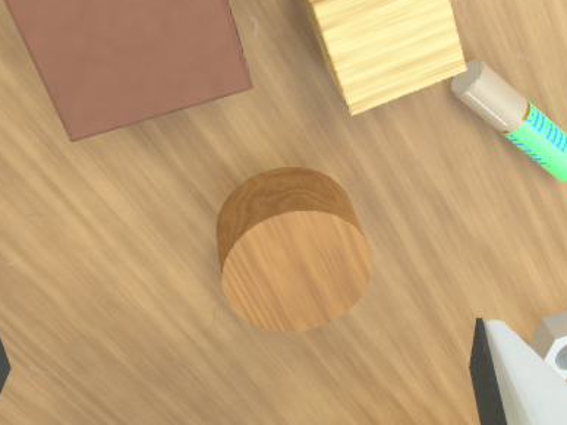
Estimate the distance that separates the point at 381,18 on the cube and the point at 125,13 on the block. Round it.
0.05 m
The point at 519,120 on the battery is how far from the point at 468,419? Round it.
0.12 m
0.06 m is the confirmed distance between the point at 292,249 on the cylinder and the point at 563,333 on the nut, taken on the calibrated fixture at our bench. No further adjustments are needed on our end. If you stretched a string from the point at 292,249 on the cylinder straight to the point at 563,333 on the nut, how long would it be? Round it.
0.06 m
